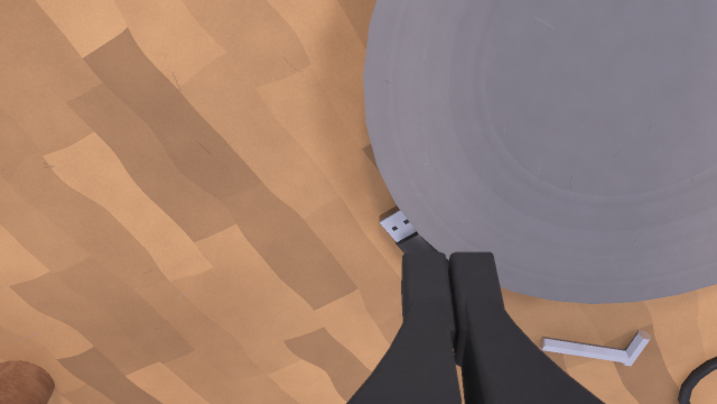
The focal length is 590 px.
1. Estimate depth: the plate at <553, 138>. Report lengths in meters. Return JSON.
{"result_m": 0.205}
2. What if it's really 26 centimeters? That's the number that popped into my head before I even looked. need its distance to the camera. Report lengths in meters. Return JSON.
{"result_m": 0.205}
